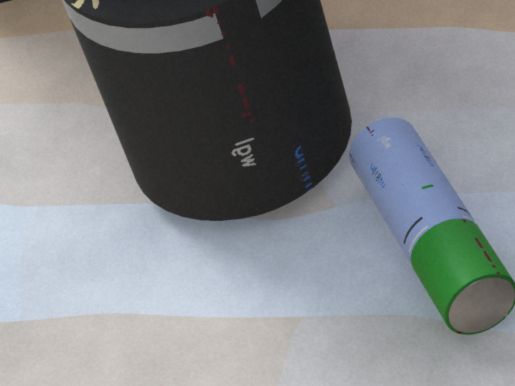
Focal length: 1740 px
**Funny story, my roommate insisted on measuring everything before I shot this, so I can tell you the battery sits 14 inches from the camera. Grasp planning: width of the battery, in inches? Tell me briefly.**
0.6 inches

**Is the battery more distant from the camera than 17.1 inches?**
nope

